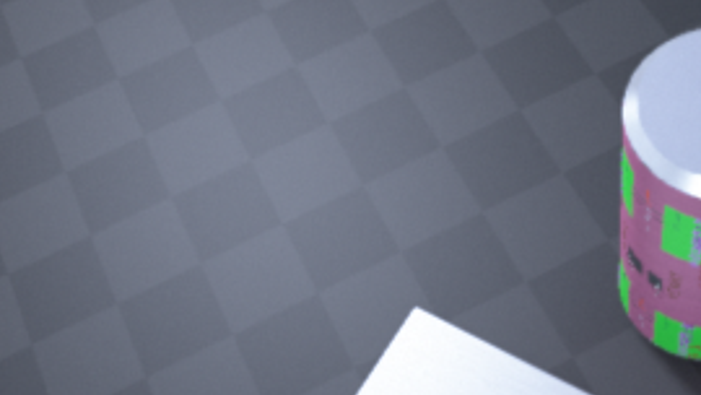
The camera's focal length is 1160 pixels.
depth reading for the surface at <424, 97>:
20.6 inches.
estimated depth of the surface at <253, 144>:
20.7 inches.
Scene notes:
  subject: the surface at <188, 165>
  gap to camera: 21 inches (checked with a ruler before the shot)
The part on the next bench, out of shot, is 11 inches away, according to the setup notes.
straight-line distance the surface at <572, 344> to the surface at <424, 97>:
5.5 inches.
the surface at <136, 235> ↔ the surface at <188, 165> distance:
1.6 inches.
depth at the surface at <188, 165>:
21 inches.
